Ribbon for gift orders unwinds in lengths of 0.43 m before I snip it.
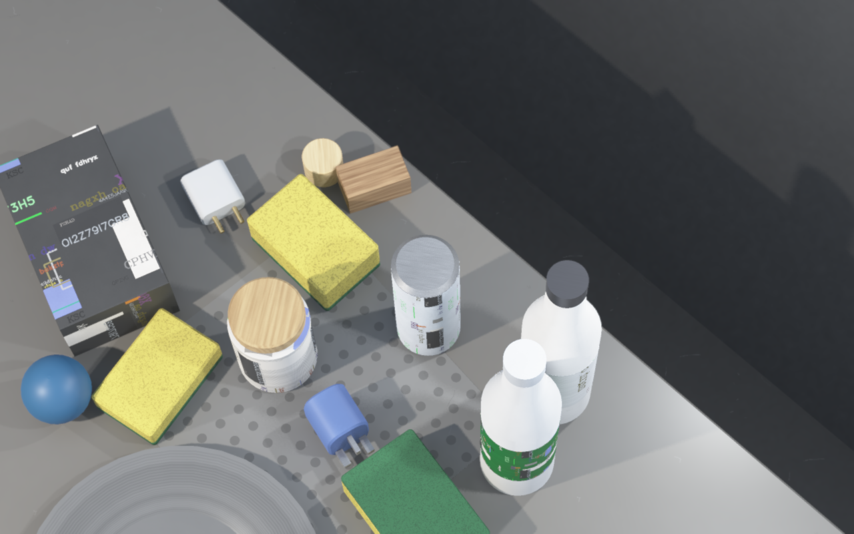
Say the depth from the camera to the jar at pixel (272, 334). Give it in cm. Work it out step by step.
True size ≈ 6.4 cm
Edge pixels: (232, 344), (311, 325)
Size in the image = sqrt((311 - 232)^2 + (344 - 325)^2) = 81 px
Focal length ≈ 1820 px
Depth = focal length * true size / size in the image = 1820 * 6.4 / 81 = 143.8 cm
